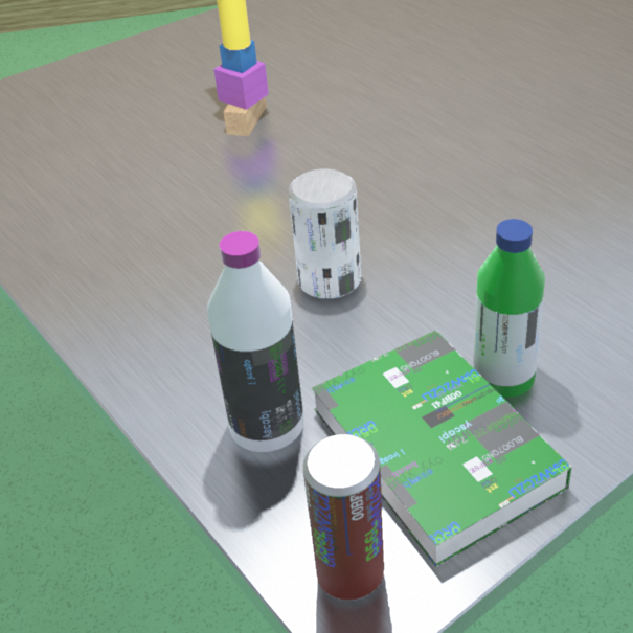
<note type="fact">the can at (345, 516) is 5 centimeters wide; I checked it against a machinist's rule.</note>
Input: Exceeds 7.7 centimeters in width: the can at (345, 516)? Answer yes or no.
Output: no
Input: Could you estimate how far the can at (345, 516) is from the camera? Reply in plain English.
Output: That's 65.5 centimeters.
